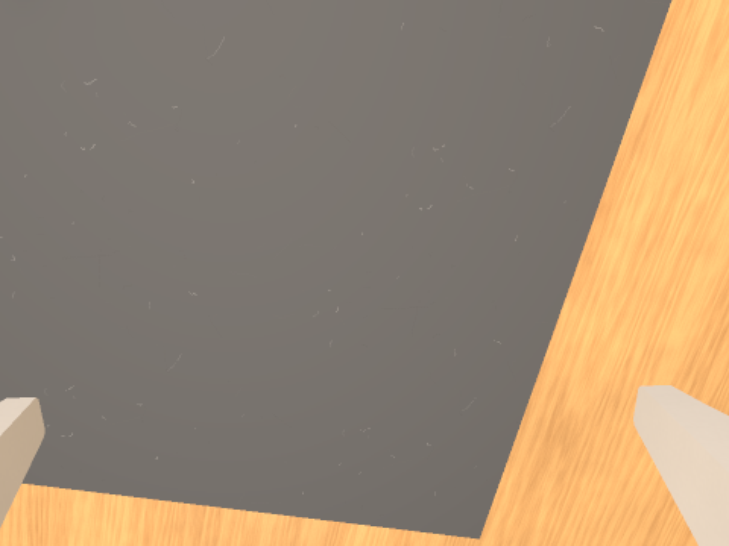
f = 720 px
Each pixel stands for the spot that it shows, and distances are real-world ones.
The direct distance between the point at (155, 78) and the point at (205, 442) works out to 19.1 cm.
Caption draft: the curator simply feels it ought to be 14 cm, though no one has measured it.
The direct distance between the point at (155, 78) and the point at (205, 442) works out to 19.1 cm.
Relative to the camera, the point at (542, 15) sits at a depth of 31.3 cm.
